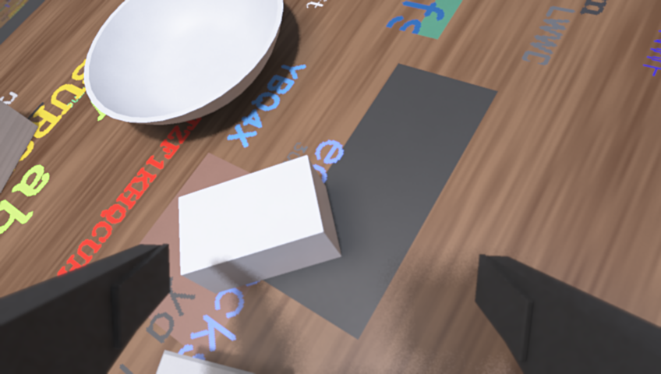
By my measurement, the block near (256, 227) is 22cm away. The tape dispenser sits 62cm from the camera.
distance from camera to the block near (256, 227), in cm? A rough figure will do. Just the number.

22

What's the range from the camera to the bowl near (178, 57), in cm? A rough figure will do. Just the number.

34

